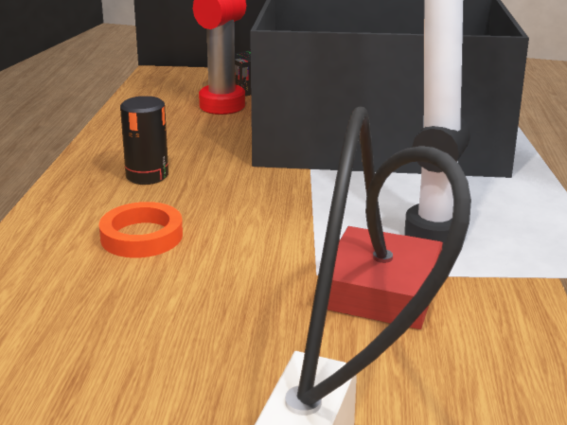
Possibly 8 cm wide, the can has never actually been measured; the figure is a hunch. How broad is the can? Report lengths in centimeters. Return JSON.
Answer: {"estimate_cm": 6}
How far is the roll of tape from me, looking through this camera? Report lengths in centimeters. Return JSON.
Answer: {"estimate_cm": 98}
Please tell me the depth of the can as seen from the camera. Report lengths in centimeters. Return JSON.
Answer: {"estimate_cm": 115}
